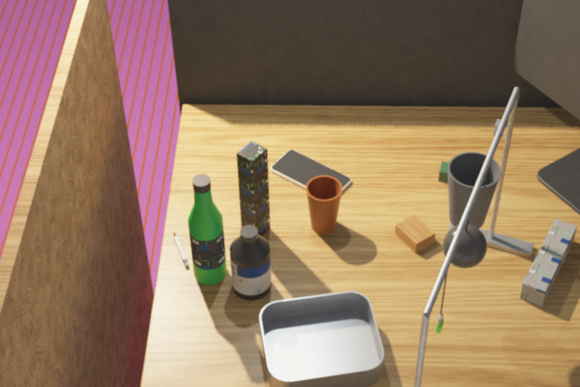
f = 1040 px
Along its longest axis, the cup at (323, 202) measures 11 cm.
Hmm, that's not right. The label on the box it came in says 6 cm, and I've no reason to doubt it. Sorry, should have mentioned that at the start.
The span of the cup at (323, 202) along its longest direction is 6 cm.
